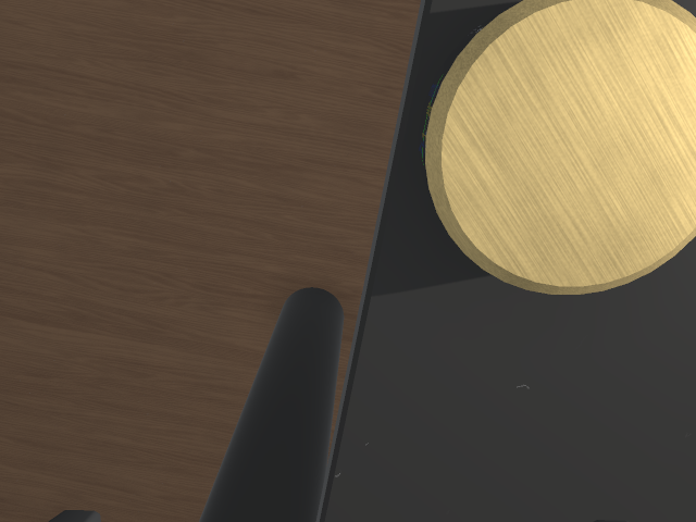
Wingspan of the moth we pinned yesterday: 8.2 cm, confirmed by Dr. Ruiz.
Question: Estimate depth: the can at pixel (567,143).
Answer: Approximately 16.2 cm.

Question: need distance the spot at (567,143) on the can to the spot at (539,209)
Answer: Approximately 1.9 cm.

